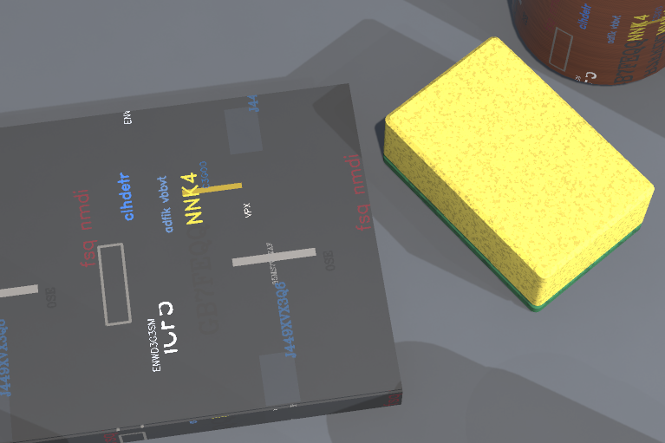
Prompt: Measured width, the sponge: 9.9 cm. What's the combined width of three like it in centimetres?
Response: 29.7 cm

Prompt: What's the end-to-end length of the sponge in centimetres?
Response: 14.3 cm

